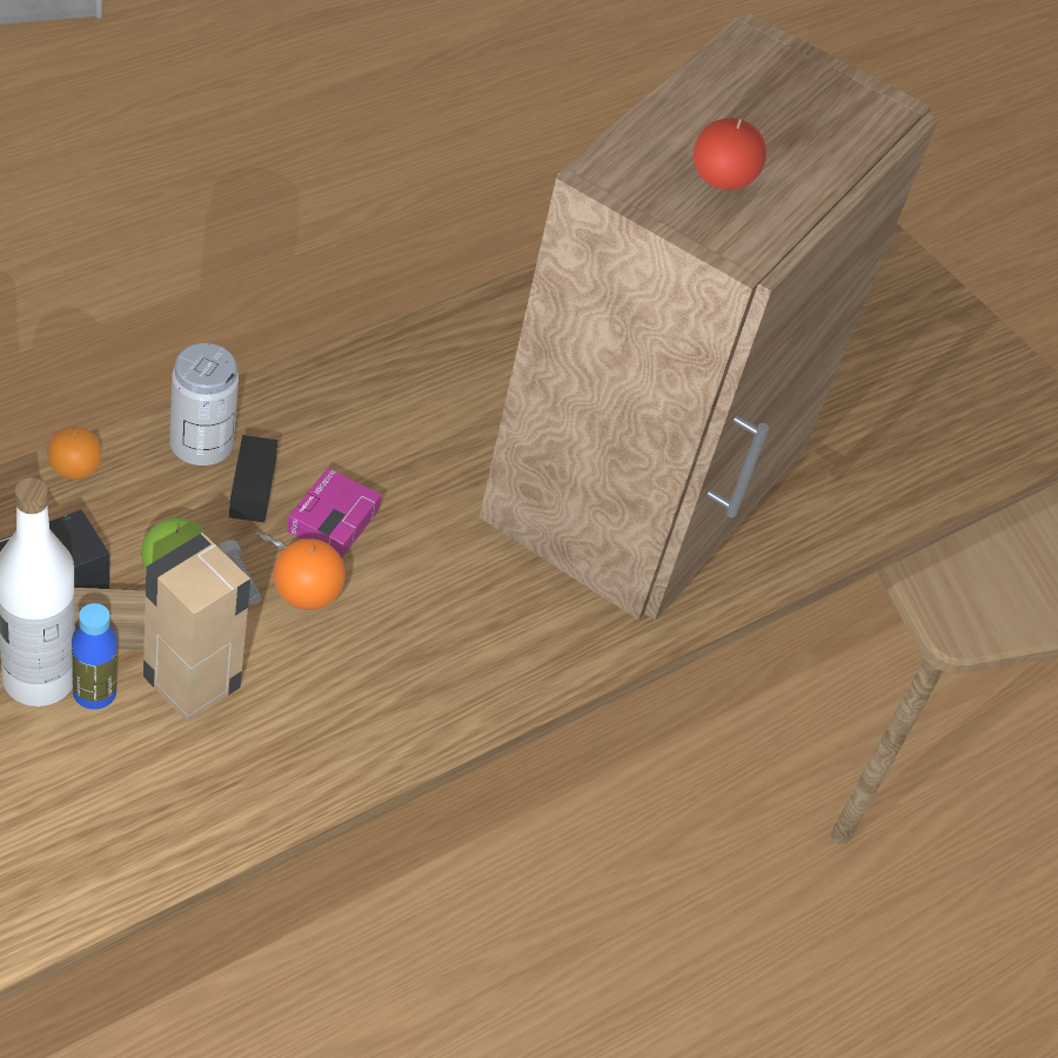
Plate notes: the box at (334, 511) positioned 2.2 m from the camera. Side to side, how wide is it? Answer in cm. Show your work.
Depth = 220.0 cm (from the question)
Opposite edges: (308, 492), (361, 533)
Span in the image = sqrt((361 - 308)**2 + (533 - 492)**2) = 67 px
Focal length ~ 2020 px
True span = depth * span in the image / focal length = 220.0 * 67 / 2020 = 7.3 cm
